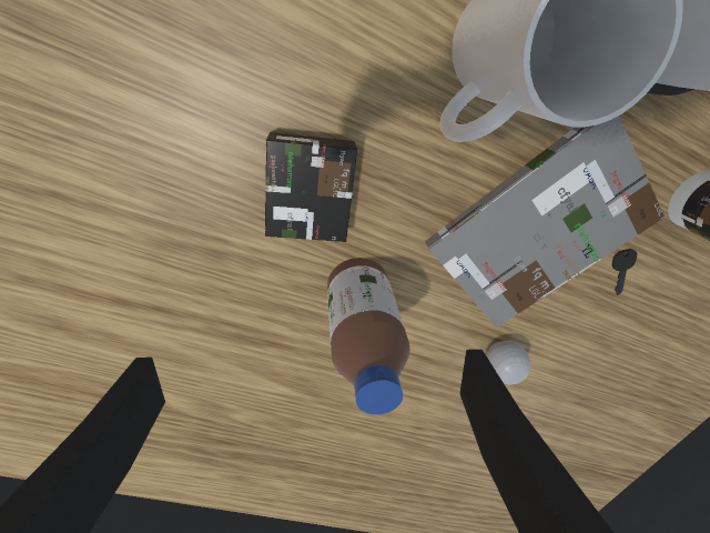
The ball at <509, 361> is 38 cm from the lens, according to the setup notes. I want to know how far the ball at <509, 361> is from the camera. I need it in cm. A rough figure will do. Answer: 38 cm
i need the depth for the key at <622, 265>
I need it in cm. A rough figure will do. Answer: 38 cm
